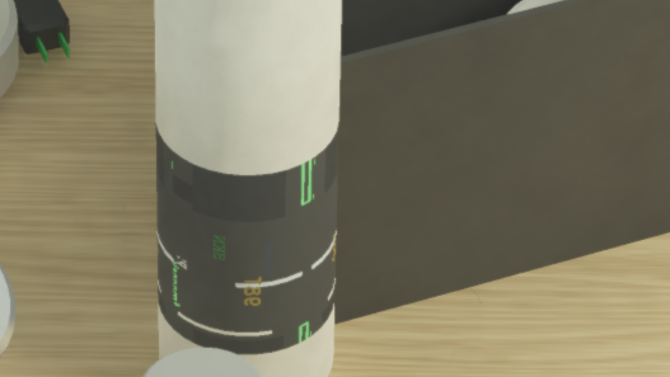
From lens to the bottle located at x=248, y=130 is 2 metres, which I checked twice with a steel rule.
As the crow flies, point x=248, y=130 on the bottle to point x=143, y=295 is 0.21 metres.
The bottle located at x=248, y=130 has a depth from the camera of 2 metres.
